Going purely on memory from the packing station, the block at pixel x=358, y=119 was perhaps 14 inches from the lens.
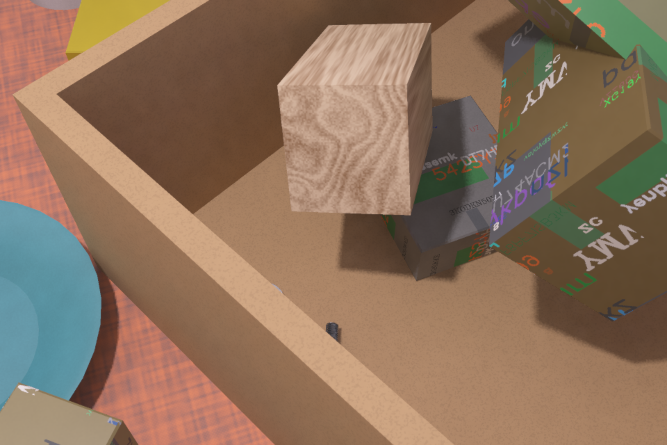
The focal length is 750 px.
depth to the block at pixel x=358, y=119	11 inches
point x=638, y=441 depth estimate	13 inches
